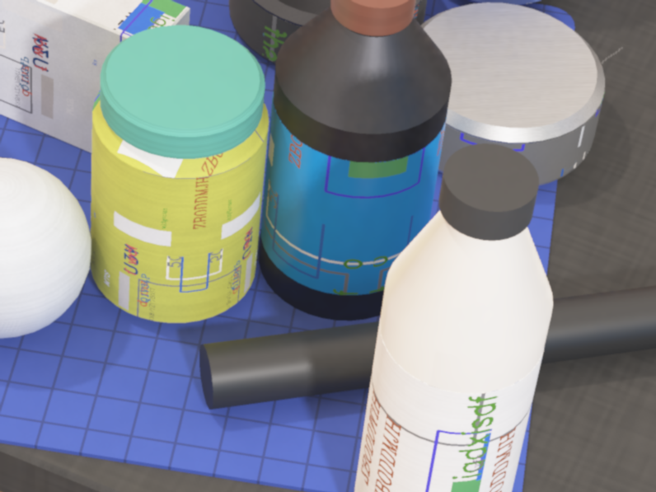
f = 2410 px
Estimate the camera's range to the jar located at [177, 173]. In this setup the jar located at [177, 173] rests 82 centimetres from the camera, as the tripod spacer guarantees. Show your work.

Depth ≈ 82.0 cm (as stated)
No estimate is needed, so the answer is 82.0 cm.
